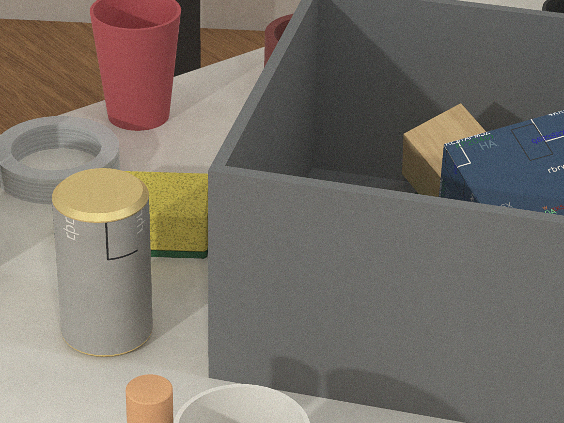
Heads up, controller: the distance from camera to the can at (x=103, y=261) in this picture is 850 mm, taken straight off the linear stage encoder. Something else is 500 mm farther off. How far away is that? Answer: 1350 mm
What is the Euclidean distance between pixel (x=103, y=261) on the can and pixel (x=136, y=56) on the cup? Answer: around 263 mm
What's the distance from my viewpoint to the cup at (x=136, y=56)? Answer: around 1074 mm
